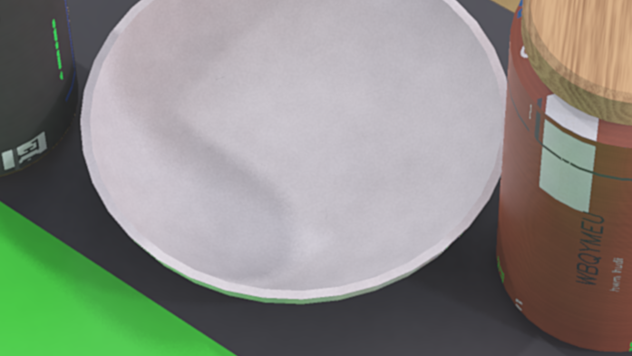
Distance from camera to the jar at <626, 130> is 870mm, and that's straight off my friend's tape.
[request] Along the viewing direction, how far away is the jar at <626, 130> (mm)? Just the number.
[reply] 870
